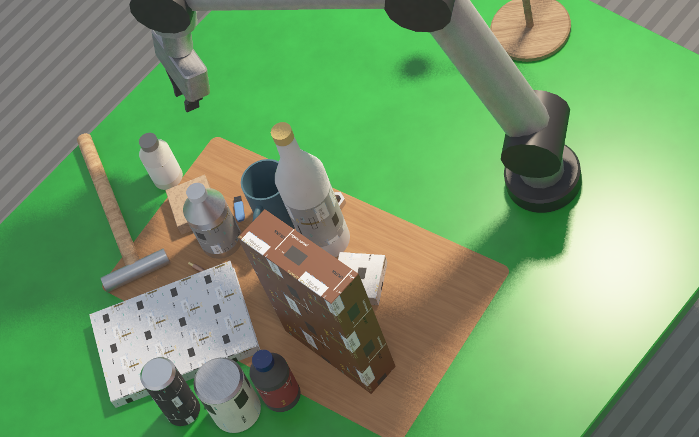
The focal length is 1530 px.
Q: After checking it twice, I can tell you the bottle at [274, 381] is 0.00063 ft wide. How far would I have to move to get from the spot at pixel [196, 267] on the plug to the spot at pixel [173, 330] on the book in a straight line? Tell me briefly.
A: About 0.4 ft apart.
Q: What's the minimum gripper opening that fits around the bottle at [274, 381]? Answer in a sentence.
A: 0.00063 ft can't be right. It looks like about 0.2 ft.
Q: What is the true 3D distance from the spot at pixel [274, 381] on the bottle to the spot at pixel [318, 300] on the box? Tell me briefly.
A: Roughly 0.7 ft in a straight line.
